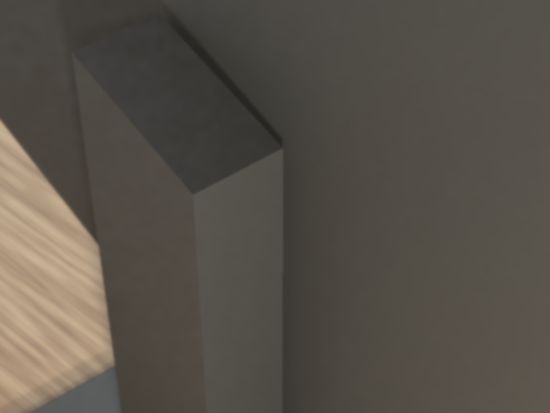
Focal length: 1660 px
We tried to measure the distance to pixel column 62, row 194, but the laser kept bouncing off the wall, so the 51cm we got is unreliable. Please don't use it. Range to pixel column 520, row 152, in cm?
30 cm
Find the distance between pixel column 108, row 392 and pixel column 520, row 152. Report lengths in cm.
39.1 cm
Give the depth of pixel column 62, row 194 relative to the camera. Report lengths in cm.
58 cm
